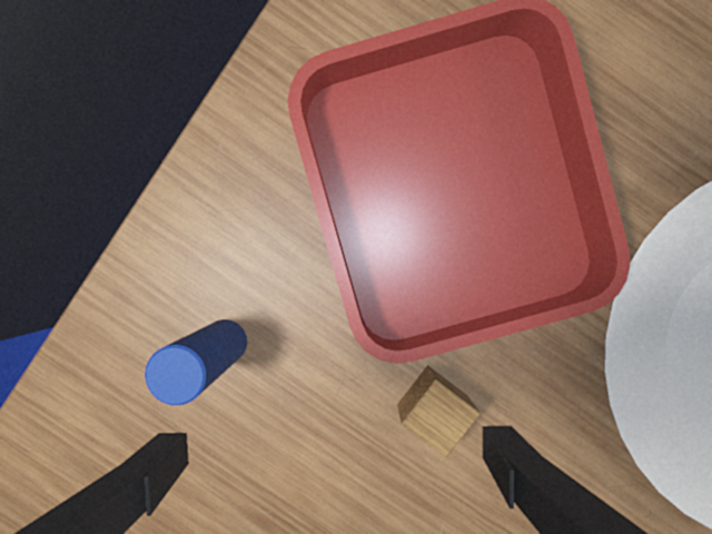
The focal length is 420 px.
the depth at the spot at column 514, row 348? Estimated at 28.1 centimeters.
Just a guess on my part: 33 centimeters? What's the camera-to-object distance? I'd estimate 28.1 centimeters.
